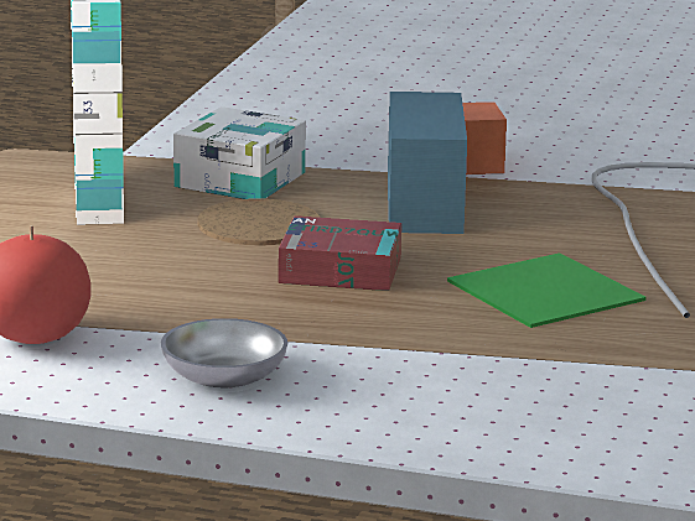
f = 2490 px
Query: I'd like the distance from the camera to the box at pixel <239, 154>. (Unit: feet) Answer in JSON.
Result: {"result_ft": 6.5}
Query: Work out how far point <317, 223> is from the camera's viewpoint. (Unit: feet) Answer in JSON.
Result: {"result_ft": 6.1}
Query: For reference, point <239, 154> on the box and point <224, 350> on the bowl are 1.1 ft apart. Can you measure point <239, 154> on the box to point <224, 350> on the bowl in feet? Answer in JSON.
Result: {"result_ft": 1.1}
